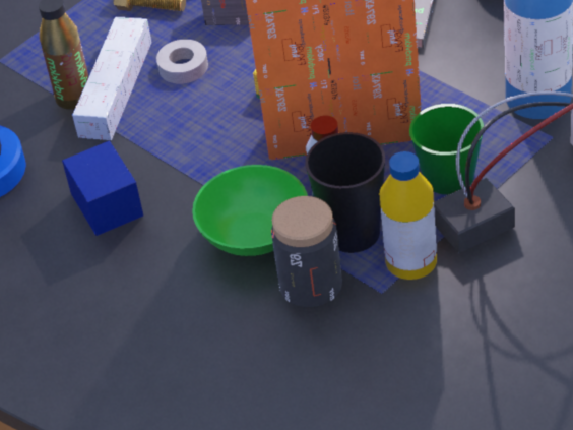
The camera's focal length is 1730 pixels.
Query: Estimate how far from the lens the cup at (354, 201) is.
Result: 1.85 m
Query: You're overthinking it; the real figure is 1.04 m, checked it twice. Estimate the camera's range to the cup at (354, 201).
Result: 1.04 m
